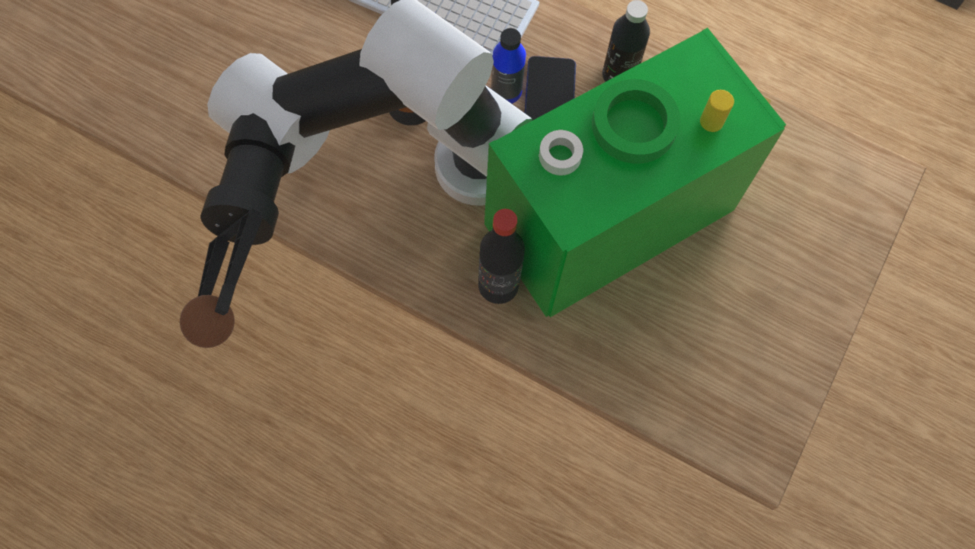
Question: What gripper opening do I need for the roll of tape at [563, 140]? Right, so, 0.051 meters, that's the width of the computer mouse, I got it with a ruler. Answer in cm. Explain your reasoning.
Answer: Depth ≈ 120.7 cm
Edge pixels: (539, 152), (582, 152)
Apparent size = 582 − 539 = 43 px
Focal length ≈ 970 px
True size = depth × apparent size ÷ focal length = 120.7 × 43 ÷ 970 = 5.4 cm
